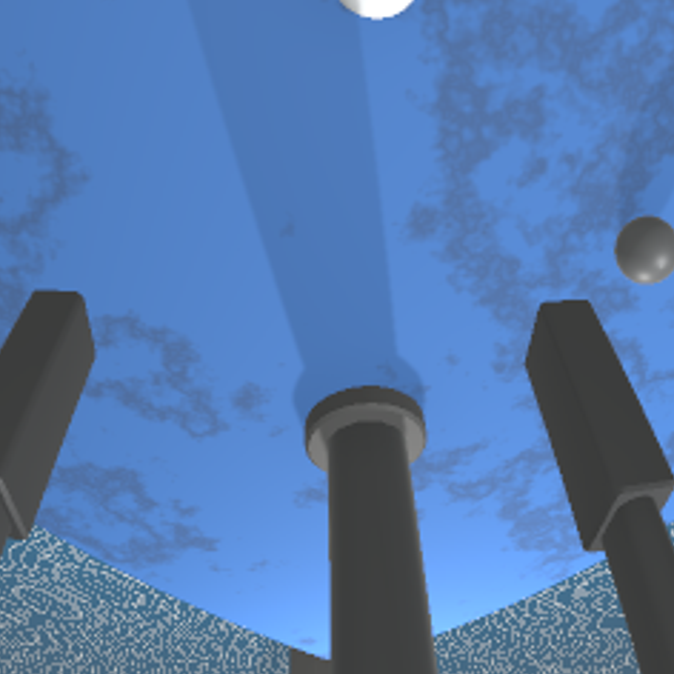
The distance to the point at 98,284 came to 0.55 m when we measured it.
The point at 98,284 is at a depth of 0.55 m.
